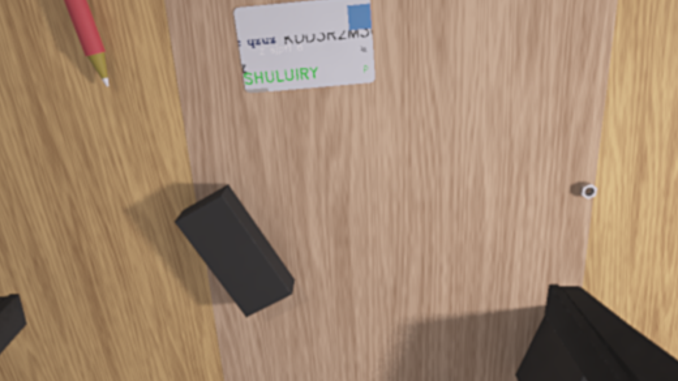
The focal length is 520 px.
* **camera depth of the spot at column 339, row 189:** 372 mm
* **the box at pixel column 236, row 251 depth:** 366 mm
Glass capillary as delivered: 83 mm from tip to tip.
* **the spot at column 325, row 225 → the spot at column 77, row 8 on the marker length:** 213 mm
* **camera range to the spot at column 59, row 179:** 373 mm
